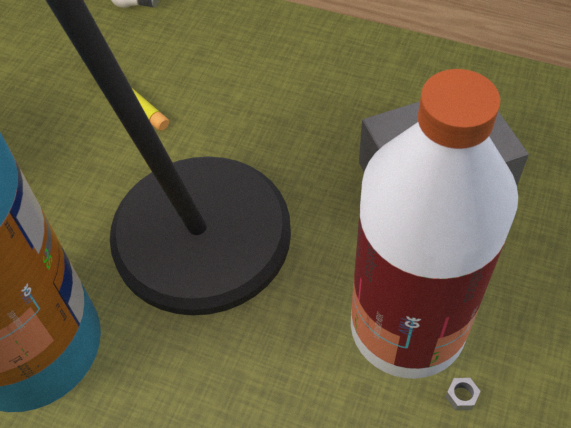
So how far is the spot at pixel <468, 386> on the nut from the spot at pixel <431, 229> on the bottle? 15.2 centimetres
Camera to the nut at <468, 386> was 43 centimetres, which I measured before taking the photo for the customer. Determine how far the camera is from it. 43 centimetres
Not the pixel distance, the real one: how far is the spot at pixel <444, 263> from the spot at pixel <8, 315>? 20.2 centimetres
